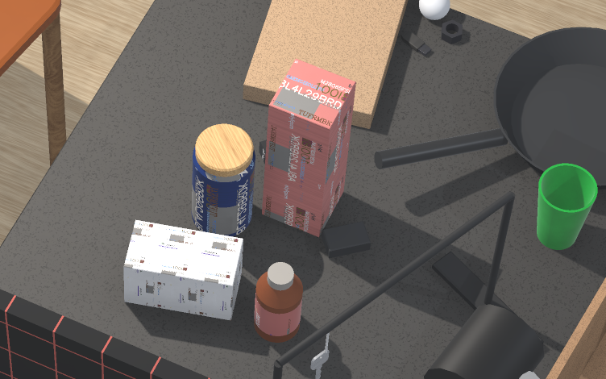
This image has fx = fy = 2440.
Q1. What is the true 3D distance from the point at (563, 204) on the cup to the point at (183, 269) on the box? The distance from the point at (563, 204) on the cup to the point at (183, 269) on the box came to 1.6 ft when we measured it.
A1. It's 1.6 ft, as stated.

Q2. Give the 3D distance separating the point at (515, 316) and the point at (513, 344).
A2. I get 0.1 ft.

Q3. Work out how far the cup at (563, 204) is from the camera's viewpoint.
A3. 9.8 ft from the camera.

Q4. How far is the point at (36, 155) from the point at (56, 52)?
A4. I get 1.2 ft.

